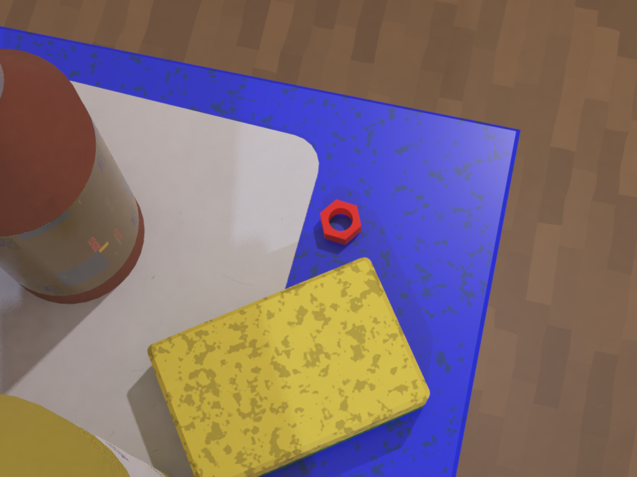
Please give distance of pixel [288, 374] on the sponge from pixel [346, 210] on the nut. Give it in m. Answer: about 0.082 metres
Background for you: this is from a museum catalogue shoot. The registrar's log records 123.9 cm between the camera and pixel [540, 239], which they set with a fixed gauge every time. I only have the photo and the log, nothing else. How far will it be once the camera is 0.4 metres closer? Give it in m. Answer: 0.839 metres
